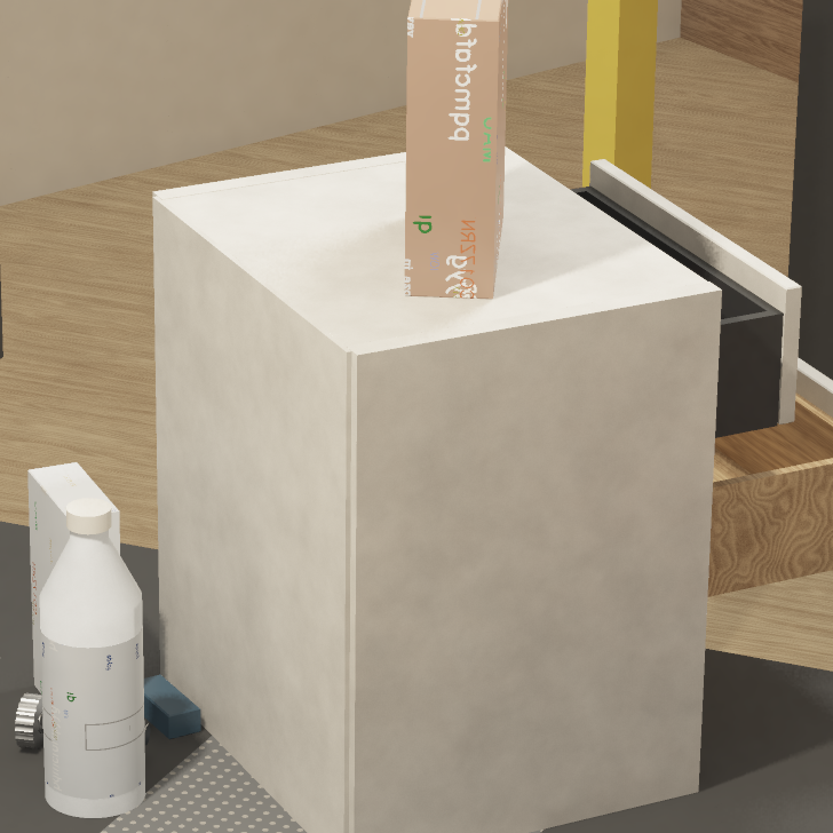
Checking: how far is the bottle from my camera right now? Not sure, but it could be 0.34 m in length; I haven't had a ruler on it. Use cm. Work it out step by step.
Actual size ≈ 22.3 cm
Edges: (88, 498), (95, 817)
Size in the image = sqrt((95 - 88)^2 + (817 - 498)^2) = 319 px
Focal length ≈ 4190 px
Distance = focal length * actual size / size in the image = 4190 * 22.3 / 319 = 292.9 cm
